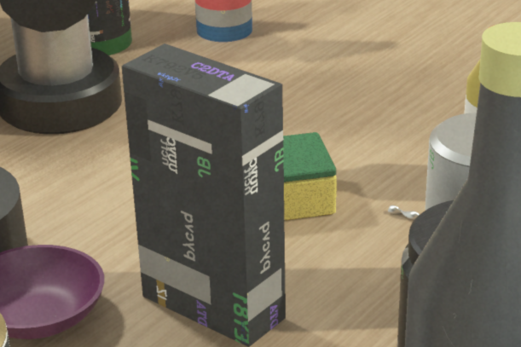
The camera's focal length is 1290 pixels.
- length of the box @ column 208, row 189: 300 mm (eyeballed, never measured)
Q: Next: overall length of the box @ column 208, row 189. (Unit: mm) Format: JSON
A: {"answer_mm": 176}
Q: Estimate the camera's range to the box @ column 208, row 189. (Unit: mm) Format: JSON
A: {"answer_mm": 769}
